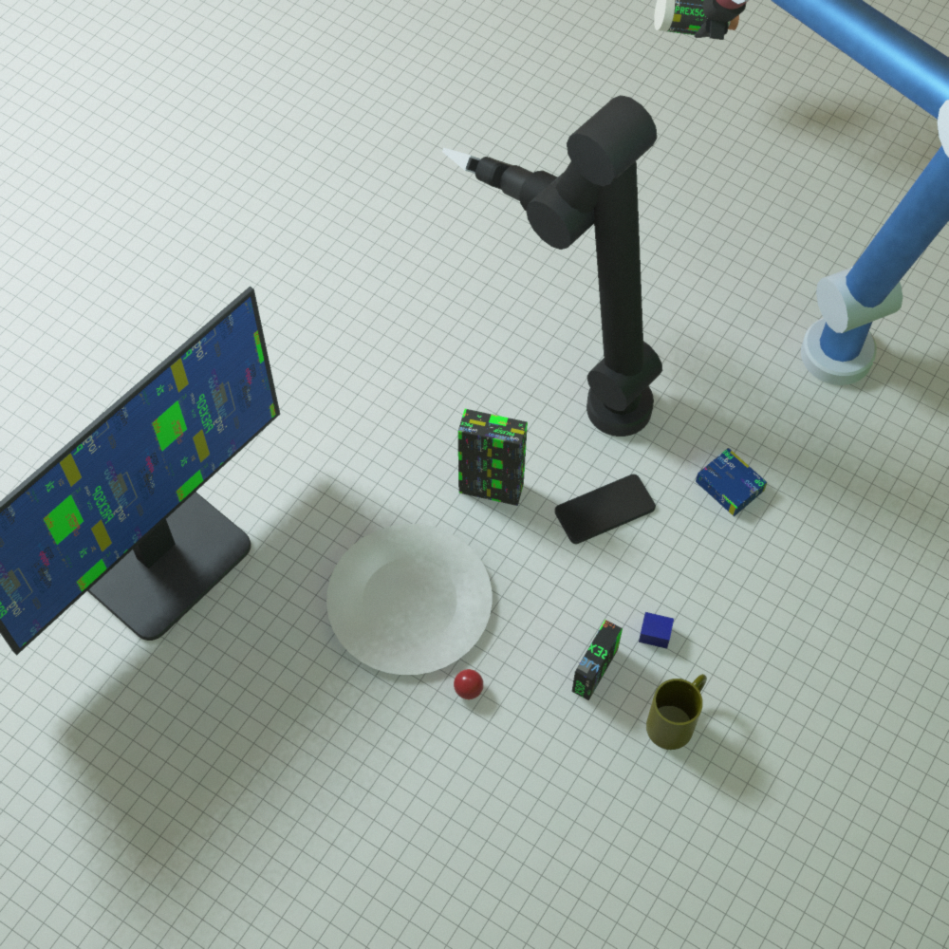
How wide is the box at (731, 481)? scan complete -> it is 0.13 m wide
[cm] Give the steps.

Actual size = 13.0 cm (from the question)
So the width is 13.0 cm.
